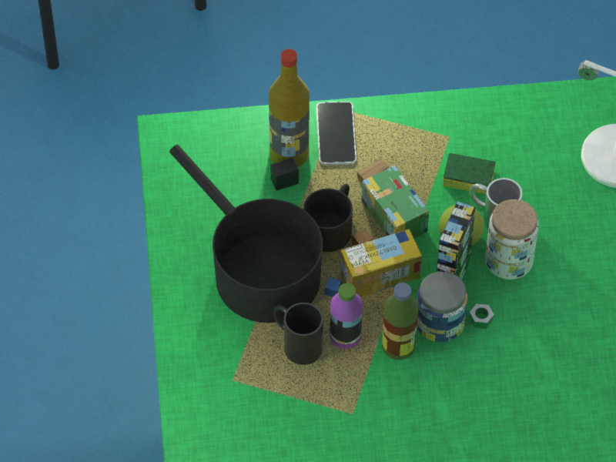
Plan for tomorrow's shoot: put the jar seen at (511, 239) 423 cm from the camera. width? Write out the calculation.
Depth ≈ 415.6 cm
Edges: (487, 235), (535, 242)
Size in the image = √((535 - 487)² + (242 - 235)²) = 49 px
Focal length ≈ 2300 px
Actual size = depth · size in the image / focal length = 415.6 · 49 / 2300 = 8.9 cm
